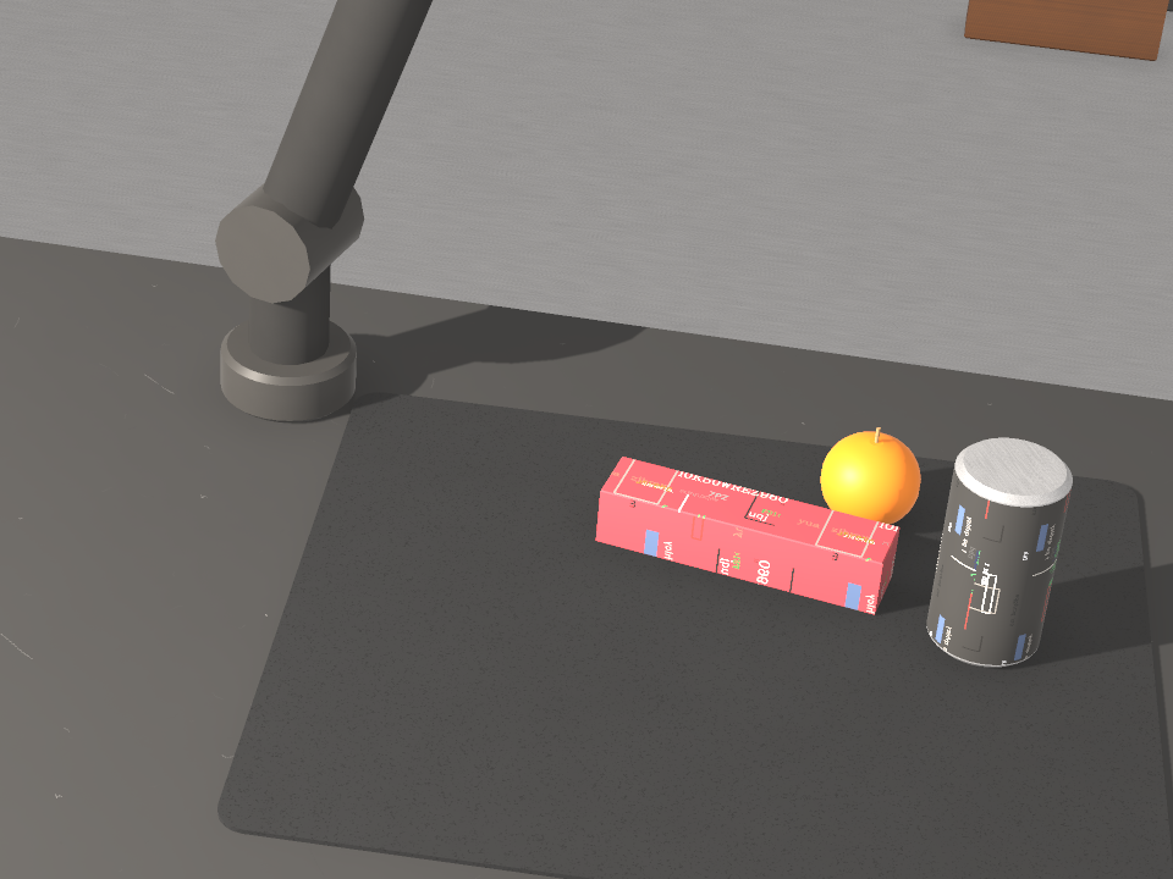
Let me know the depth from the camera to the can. The range from the camera to the can is 1.54 m.
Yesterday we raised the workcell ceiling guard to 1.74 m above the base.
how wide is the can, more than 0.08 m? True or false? False.
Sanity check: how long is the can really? The span of the can along its longest direction is 0.13 m.
